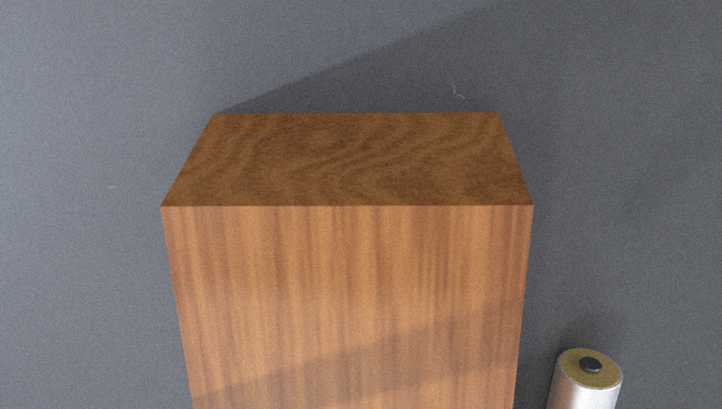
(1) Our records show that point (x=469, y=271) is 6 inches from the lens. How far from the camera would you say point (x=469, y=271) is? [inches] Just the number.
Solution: 6
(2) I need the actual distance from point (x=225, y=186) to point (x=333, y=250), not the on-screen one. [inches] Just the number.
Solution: 1
